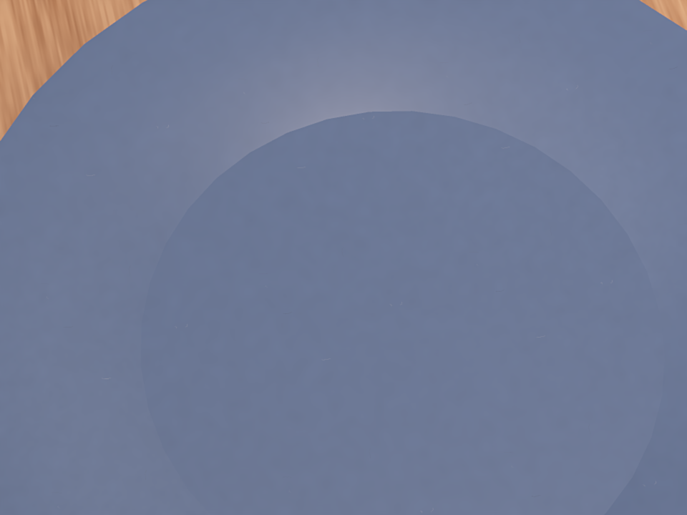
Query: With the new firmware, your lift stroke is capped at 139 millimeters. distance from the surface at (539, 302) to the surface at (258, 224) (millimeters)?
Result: 84 millimeters.
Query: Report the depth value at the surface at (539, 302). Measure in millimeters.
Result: 487 millimeters.
